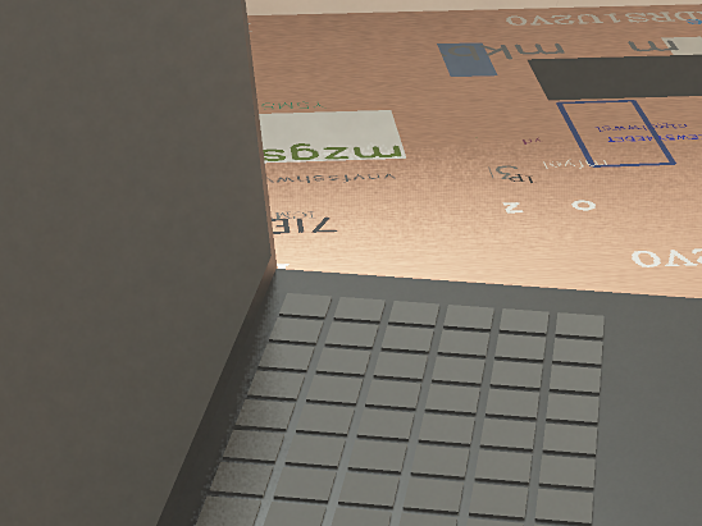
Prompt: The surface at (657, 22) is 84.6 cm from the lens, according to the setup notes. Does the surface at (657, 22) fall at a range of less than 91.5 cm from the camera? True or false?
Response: True

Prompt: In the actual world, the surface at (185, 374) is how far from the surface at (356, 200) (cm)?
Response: 19.7 cm

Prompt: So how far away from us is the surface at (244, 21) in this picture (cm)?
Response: 56.1 cm

